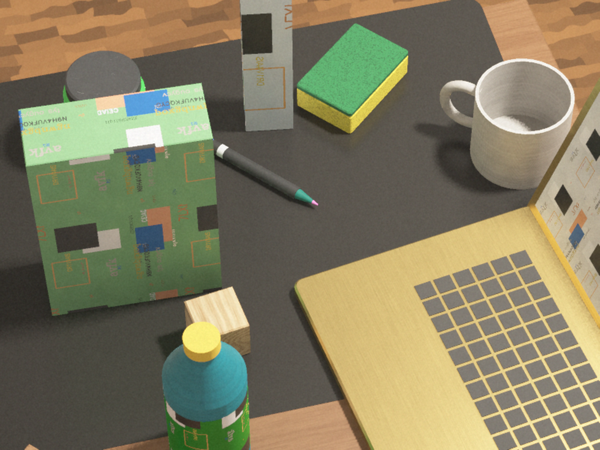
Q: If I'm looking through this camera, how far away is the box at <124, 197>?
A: ~5.8 feet
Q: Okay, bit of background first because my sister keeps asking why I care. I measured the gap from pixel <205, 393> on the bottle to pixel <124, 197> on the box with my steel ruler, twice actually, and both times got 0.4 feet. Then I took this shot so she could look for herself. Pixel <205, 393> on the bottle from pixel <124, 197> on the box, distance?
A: 0.4 feet
